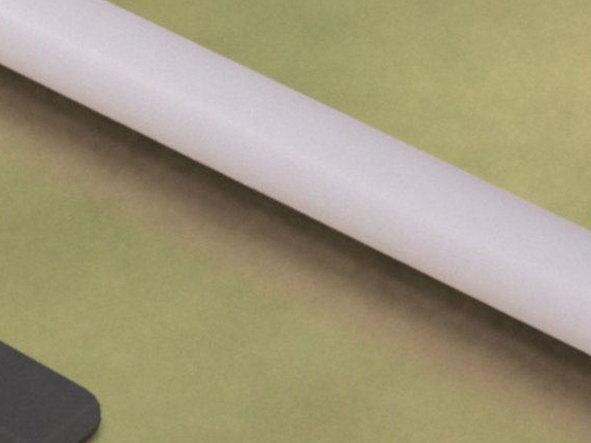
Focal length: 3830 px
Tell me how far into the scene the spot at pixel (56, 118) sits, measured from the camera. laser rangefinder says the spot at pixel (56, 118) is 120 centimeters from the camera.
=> 120 centimeters
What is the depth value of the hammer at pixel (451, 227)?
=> 111.3 centimeters
